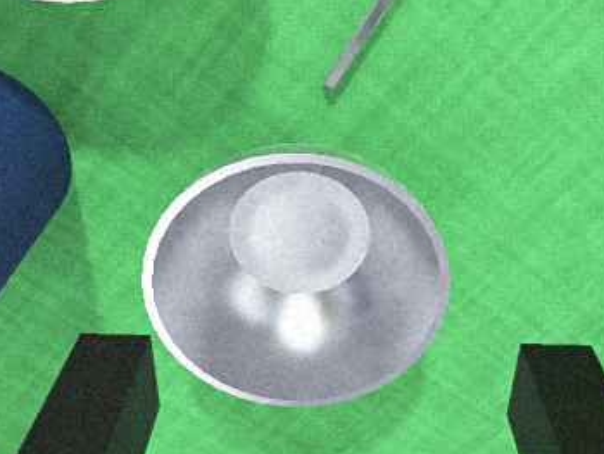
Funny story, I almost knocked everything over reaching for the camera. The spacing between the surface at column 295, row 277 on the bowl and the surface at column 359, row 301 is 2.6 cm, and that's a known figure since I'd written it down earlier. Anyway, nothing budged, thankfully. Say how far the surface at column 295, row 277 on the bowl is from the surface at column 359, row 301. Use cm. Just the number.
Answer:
2.6
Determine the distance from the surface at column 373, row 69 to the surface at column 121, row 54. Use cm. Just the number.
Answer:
8.2
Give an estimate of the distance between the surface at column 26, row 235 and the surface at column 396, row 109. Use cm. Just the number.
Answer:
12.5
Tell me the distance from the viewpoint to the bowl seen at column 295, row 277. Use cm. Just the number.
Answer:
25.9
